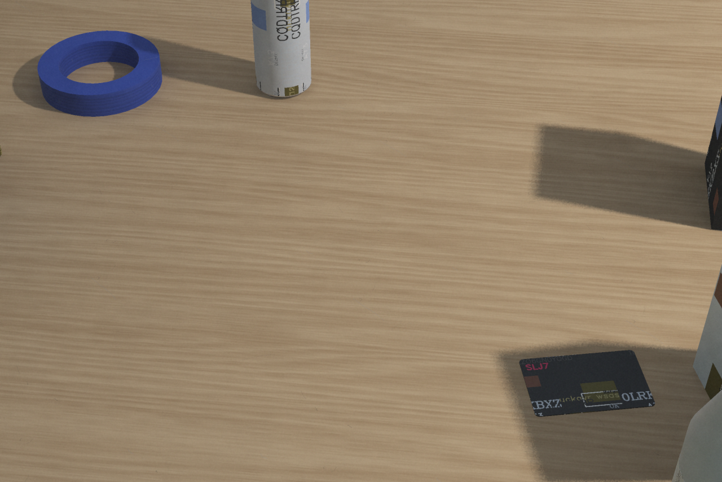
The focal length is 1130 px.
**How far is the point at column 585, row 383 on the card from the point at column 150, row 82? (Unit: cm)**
51.1cm

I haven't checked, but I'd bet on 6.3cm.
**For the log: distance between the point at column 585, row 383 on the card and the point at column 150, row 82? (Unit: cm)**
51.1cm

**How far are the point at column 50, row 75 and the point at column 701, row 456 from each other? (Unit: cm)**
72.3cm

